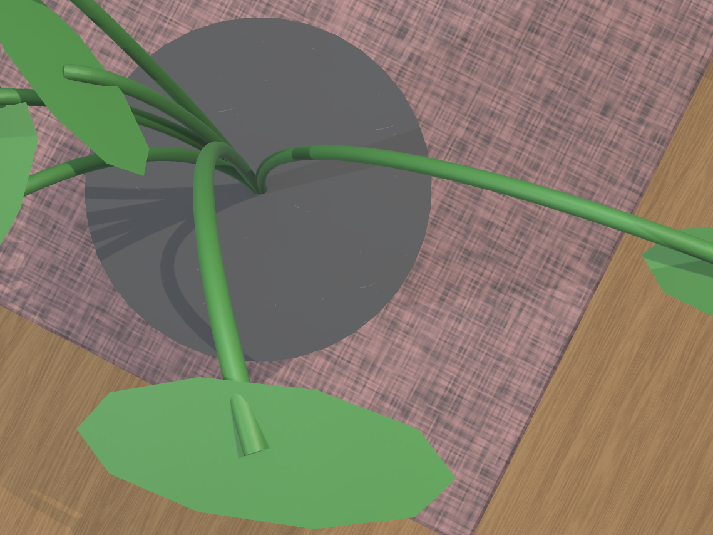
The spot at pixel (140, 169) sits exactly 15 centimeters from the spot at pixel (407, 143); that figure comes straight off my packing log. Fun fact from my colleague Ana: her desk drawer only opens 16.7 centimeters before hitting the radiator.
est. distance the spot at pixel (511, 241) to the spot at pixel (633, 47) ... 8.3 centimeters.
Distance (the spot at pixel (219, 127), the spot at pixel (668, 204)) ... 60.3 centimeters.
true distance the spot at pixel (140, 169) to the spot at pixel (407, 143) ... 15 centimeters.
